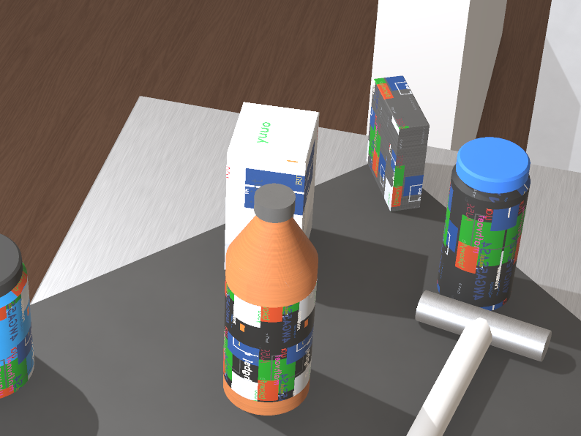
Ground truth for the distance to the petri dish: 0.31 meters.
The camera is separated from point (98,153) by 3 meters.
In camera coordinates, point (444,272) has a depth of 1.41 meters.
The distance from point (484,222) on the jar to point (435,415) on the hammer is 0.17 meters.
